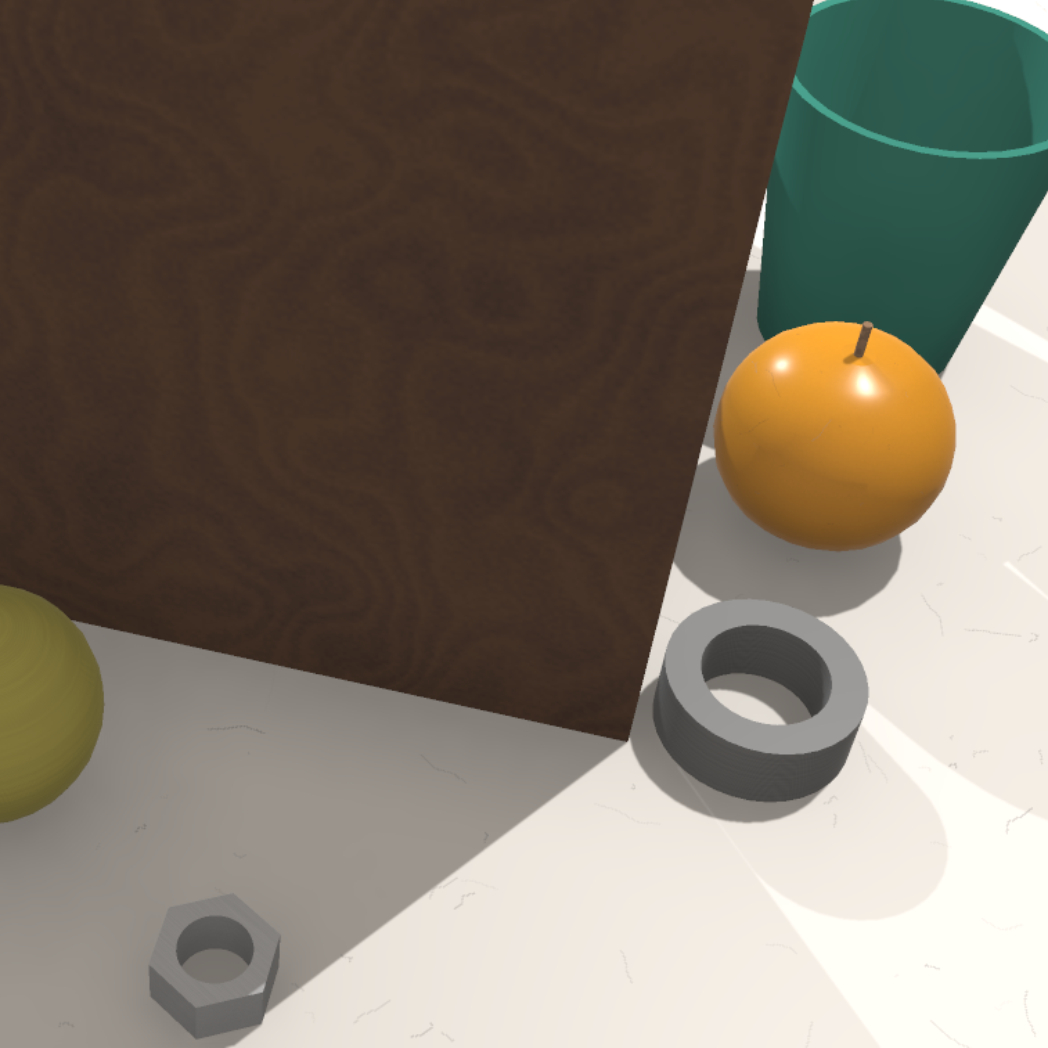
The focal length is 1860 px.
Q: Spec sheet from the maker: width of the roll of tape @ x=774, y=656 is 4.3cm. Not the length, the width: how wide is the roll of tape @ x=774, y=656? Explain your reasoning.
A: Physical span = 4.3 cm (your figure)
No estimate is needed, so the answer is 4.3 cm.
